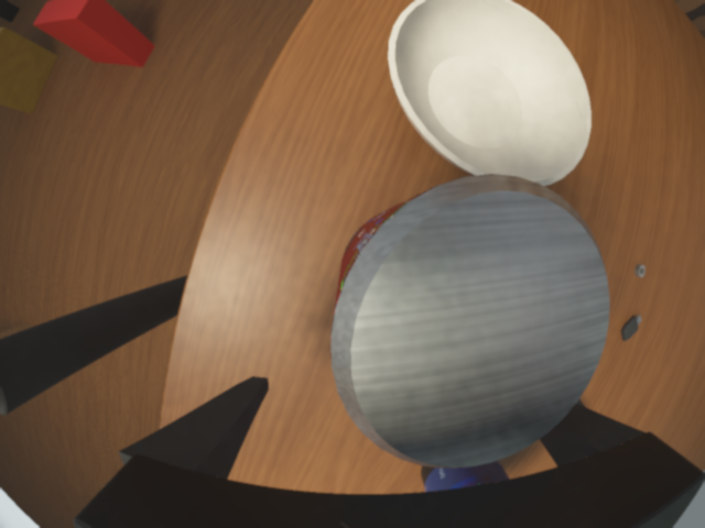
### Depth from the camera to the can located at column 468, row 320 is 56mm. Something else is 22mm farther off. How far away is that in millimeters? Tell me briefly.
Going by the figure you gave, it's 78mm.

